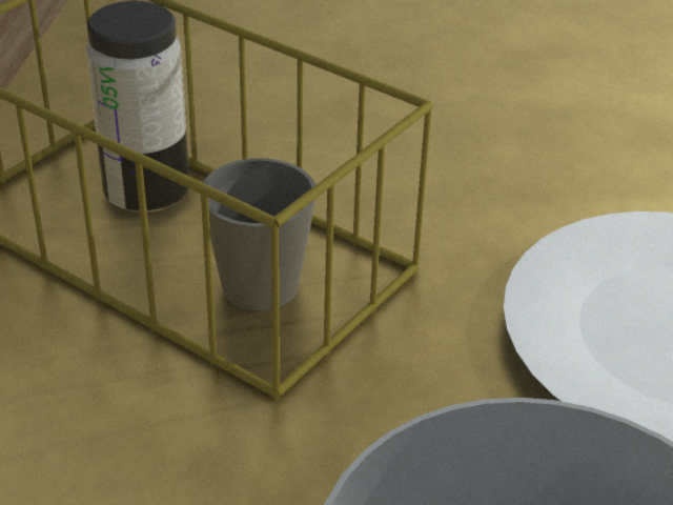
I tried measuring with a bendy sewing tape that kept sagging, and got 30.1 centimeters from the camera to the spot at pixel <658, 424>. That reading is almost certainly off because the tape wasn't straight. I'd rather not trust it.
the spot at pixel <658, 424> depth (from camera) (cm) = 70.9
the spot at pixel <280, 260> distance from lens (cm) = 76.8
